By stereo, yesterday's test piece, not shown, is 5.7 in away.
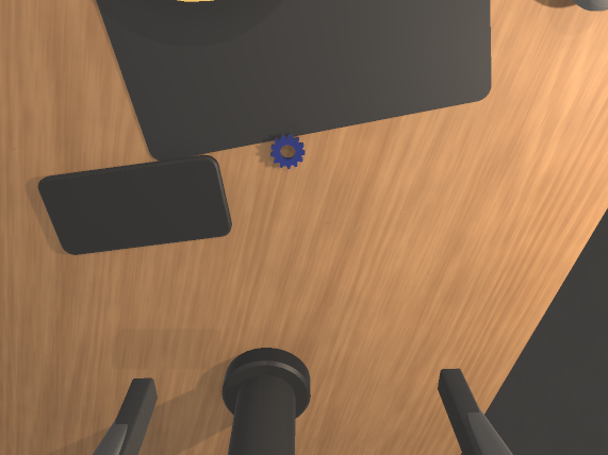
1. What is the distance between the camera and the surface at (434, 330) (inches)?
17.7 in
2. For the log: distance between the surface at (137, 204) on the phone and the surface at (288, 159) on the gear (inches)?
5.2 in
